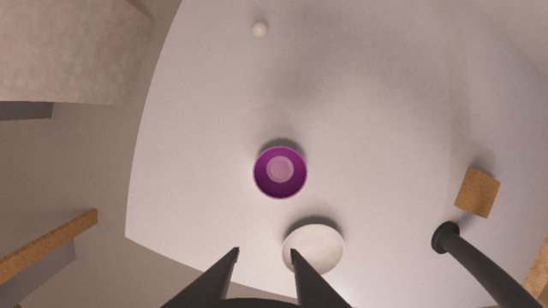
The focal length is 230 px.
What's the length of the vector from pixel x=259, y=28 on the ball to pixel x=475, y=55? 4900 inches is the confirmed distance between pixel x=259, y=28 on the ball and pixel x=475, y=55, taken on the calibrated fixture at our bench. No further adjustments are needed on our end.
I think there's been a mix-up: it looks like 21.6 inches, not 4900 inches.

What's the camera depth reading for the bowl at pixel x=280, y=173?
~18 inches

